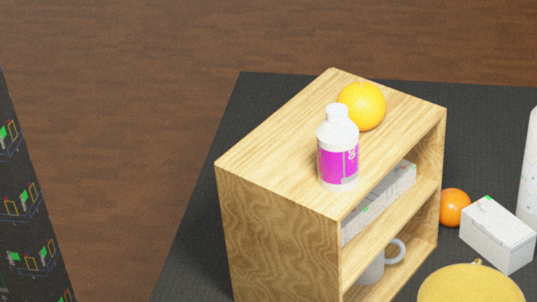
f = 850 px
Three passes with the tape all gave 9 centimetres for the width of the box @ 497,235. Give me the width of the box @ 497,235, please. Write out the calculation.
True size ≈ 9.0 cm (given)
Answer: 9.0 cm
